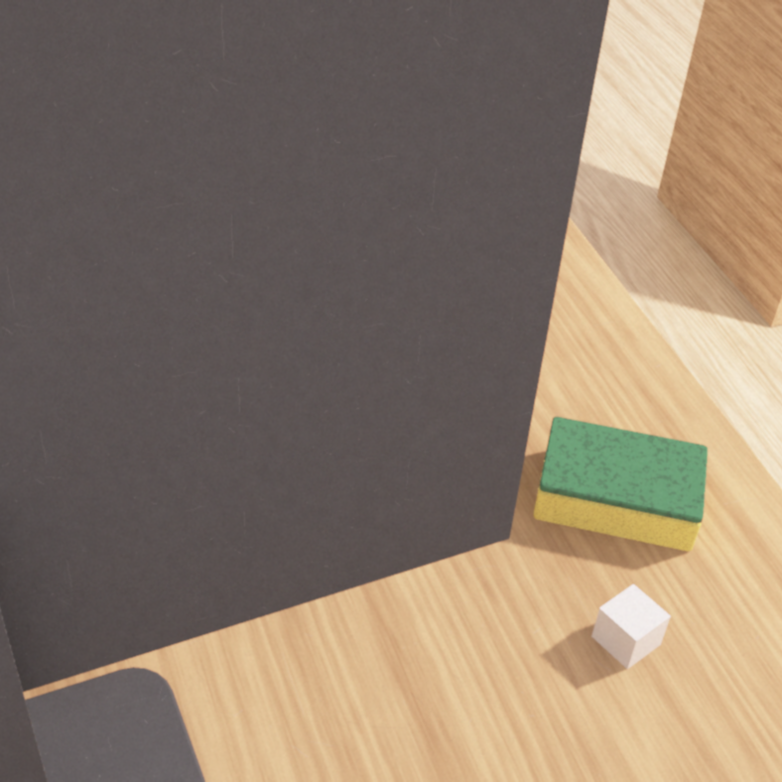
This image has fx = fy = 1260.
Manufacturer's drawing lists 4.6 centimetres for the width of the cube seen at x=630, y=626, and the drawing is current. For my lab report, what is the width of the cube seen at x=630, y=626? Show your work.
Real size = 4.6 cm (as stated)
So the width is 4.6 cm.
